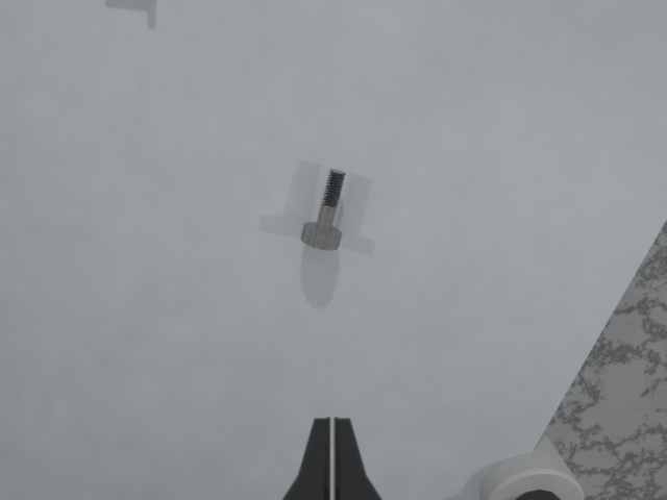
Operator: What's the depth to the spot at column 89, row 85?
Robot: 10.8 inches
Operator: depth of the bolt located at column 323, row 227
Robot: 11.3 inches
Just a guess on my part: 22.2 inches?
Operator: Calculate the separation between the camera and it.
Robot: 11.3 inches
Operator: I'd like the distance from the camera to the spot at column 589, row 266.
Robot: 12.5 inches
